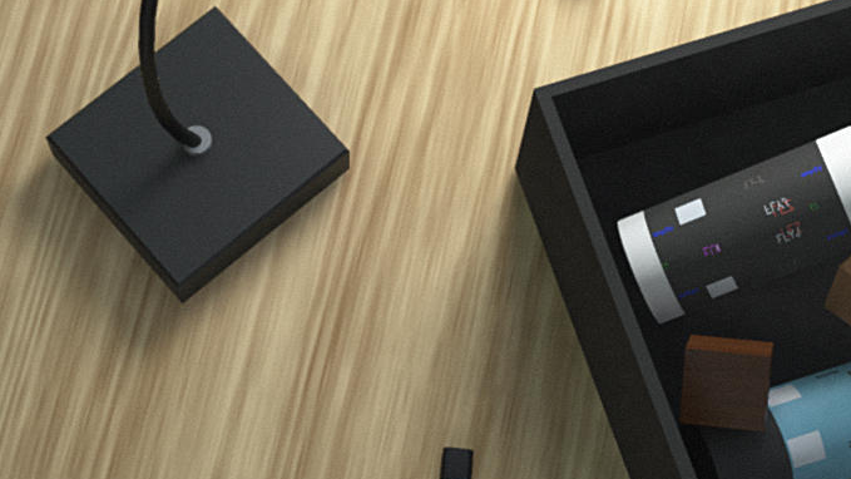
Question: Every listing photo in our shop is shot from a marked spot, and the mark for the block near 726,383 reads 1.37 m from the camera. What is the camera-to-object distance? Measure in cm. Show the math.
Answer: Distance from the camera = 137.0 cm (as stated)
So the depth is 137.0 cm.
